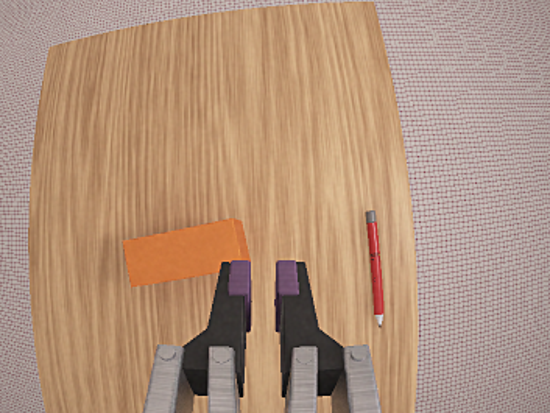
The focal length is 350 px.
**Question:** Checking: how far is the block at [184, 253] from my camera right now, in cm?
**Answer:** 33.2 centimeters.

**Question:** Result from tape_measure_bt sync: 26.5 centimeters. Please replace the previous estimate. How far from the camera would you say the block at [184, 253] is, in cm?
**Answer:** 26.5 centimeters.

